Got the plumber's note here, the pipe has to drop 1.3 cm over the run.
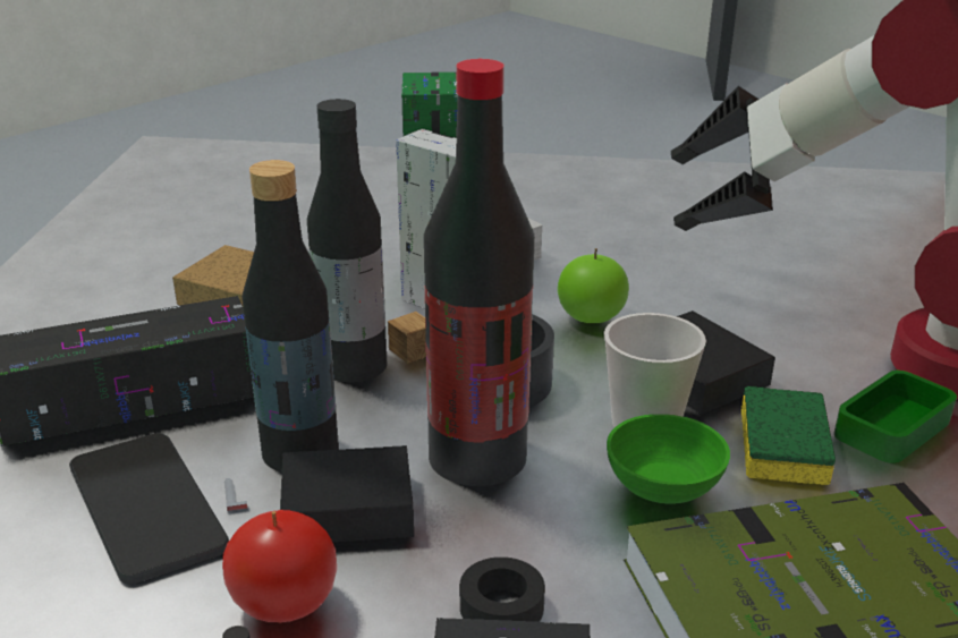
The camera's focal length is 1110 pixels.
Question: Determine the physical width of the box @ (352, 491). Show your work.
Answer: Depth ≈ 77.2 cm
Edge pixels: (281, 499), (411, 491)
Span in pixels = √((411 - 281)² + (499 - 491)²) = 130 px
Real span = depth × span in pixels / focal length = 77.2 × 130 / 1110 = 9.0 cm
